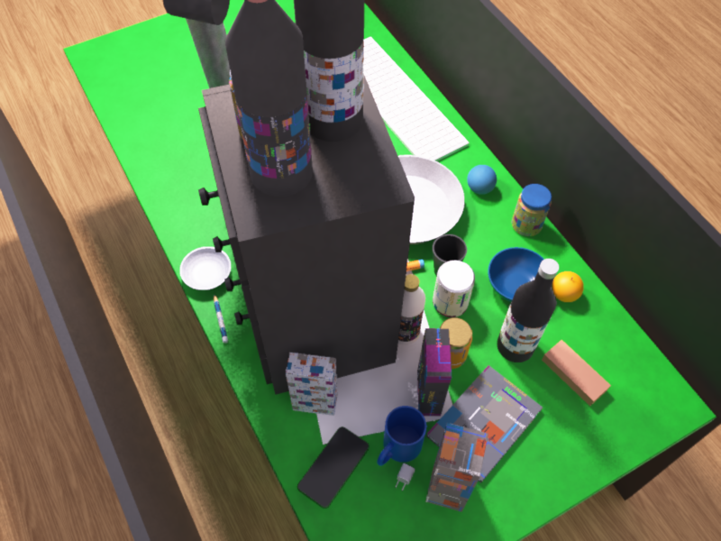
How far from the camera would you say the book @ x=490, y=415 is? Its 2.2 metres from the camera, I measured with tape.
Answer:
2.2 metres
